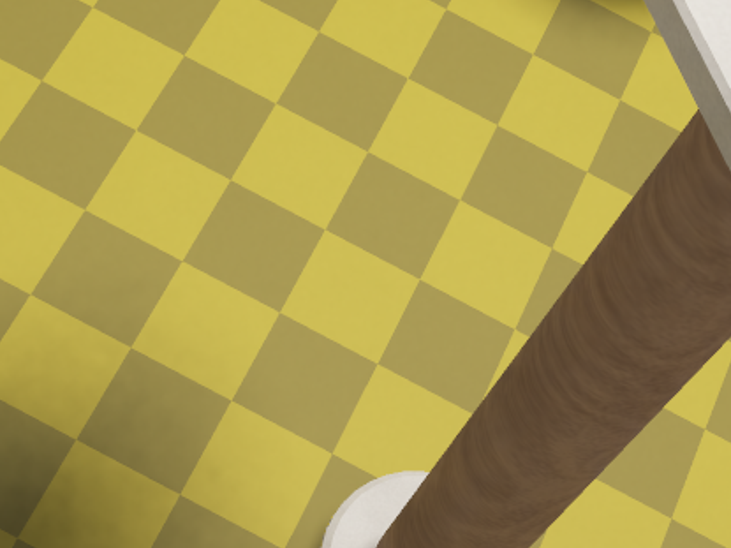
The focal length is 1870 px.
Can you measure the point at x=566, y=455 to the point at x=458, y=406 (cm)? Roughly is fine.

Looks like 14 cm.

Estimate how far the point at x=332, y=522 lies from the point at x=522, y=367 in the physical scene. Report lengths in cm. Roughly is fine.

Around 13 cm, point to point.

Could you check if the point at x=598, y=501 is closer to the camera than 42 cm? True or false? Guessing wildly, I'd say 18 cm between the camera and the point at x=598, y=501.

false

